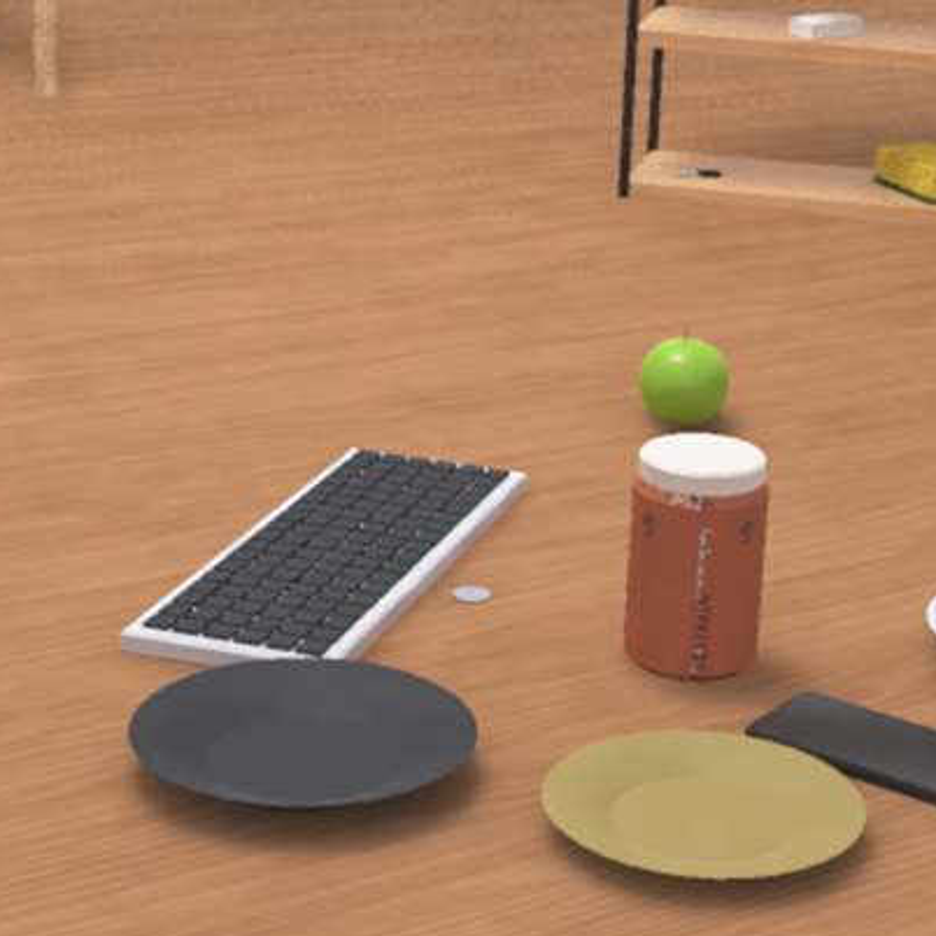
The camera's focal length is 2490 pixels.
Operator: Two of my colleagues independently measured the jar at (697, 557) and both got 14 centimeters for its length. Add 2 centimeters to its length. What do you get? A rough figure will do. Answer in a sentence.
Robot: Going by the figure you gave, it's 16 centimeters.
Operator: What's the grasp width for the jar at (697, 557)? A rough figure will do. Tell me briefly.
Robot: 8 centimeters
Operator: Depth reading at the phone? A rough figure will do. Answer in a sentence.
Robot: The depth is 134 centimeters.
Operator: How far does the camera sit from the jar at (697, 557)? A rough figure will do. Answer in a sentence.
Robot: The depth is 140 centimeters.
